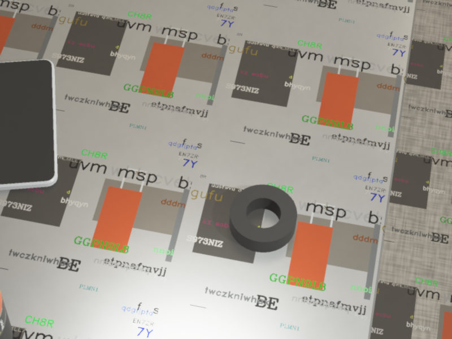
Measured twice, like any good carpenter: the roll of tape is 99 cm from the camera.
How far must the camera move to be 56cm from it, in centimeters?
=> 43cm
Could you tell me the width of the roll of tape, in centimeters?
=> 6.1cm
